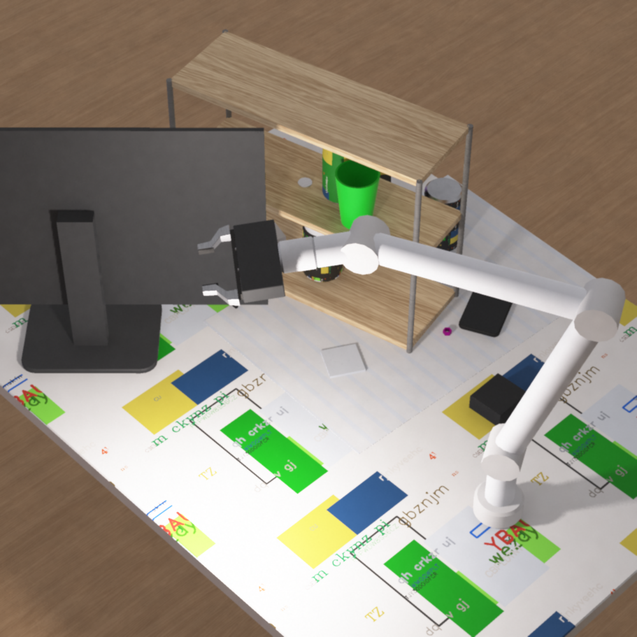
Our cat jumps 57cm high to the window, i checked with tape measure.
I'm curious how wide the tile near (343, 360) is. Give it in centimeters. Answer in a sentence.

The width across the tile near (343, 360) works out to 6cm.

